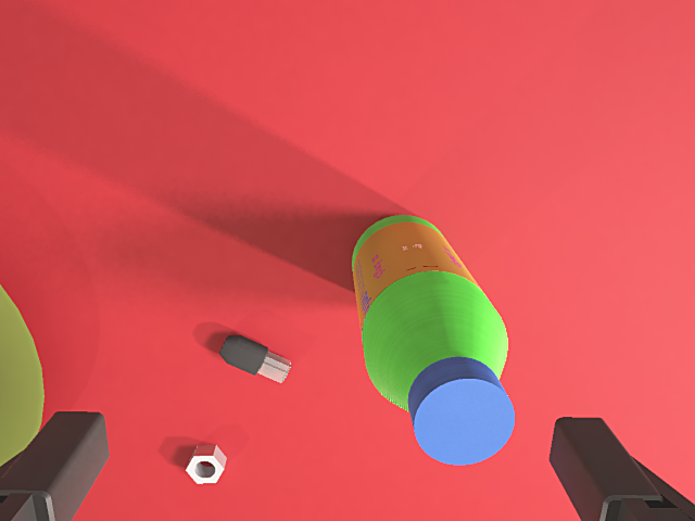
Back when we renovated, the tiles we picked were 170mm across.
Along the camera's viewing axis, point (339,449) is 341mm out.
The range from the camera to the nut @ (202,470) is 337mm.
